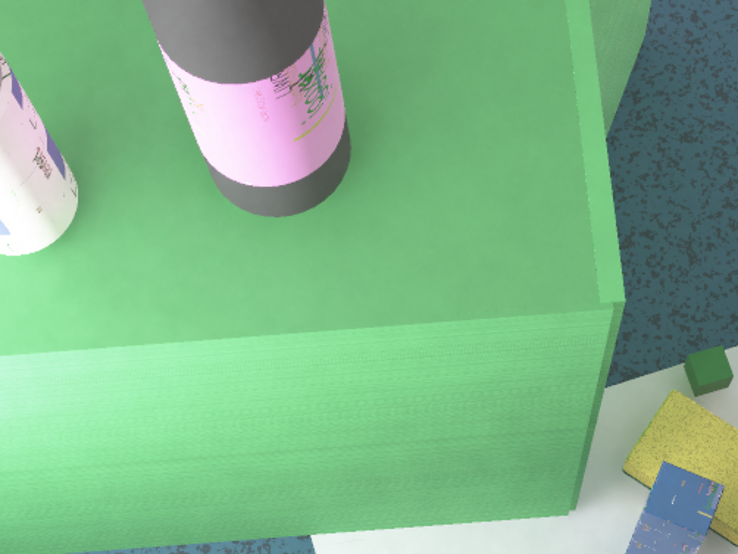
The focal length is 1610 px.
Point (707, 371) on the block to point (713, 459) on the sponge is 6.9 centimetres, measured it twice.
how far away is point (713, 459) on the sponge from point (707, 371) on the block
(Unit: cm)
6.9
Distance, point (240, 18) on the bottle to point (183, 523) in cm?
59.8
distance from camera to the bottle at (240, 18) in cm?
61.6
